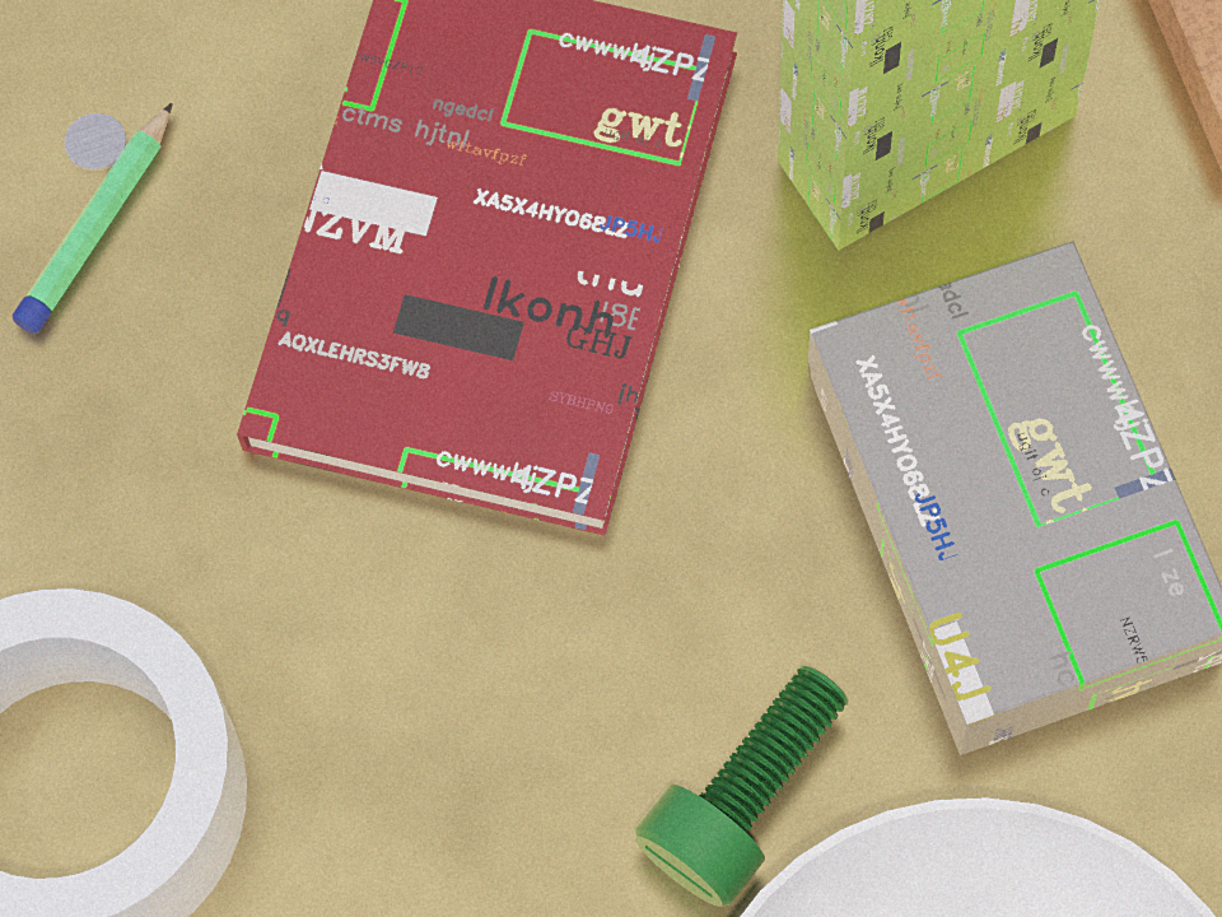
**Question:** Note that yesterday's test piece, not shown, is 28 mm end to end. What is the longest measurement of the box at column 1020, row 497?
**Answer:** Around 144 mm, longest side.

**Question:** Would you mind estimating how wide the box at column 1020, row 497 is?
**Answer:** It's about 95 mm across.

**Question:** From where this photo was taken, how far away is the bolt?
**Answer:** 1122 mm or so.

